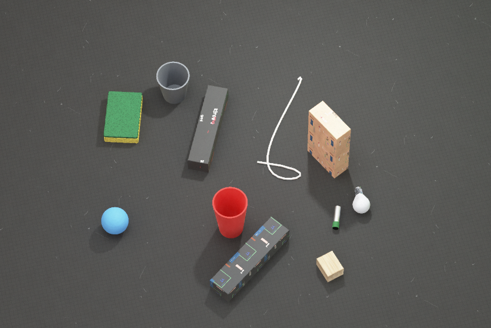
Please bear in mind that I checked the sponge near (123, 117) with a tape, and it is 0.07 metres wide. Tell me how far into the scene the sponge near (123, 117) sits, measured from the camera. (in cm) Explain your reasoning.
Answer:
True size = 7.0 cm (given)
Edge pixels: (106, 115), (140, 118)
Size in pixels = sqrt((140 - 106)^2 + (118 - 115)^2) = 34 px
Focal length: about 1860 px
Distance = focal length * true size / size in pixels = 1860 * 7.0 / 34 = 382.9 cm
